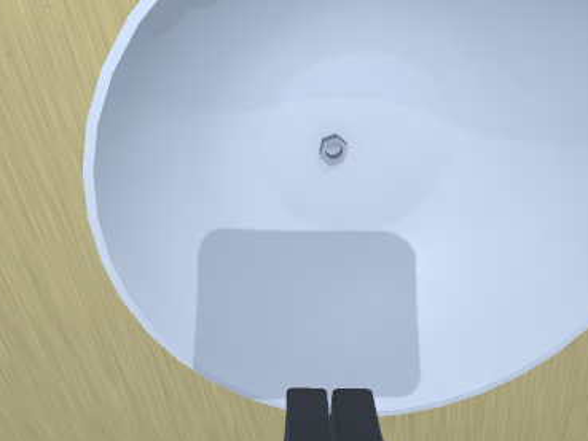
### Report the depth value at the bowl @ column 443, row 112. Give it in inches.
8.3

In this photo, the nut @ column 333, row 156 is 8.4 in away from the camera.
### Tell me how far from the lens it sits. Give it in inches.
8.4

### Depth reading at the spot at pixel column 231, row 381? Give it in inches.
7.9

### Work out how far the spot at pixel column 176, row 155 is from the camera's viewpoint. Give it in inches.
7.6

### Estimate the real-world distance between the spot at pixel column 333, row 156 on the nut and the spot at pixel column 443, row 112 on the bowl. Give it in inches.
1.8

